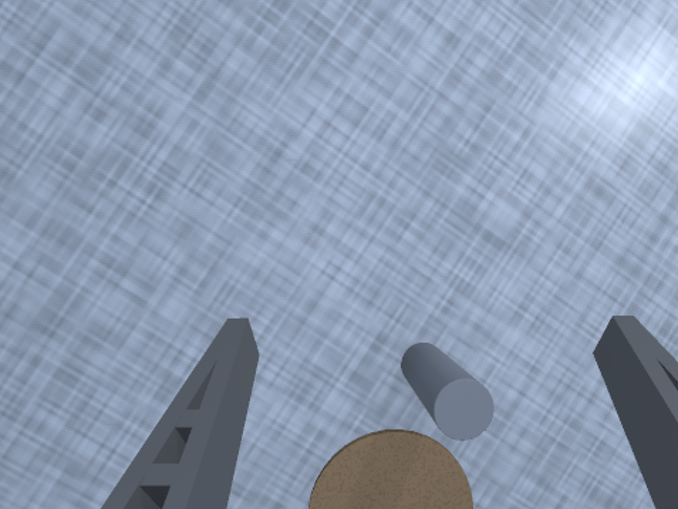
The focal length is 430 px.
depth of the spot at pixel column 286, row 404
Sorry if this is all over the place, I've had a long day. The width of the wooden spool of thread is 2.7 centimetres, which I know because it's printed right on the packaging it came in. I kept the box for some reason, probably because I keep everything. 24.1 centimetres
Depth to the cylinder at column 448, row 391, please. 17 centimetres
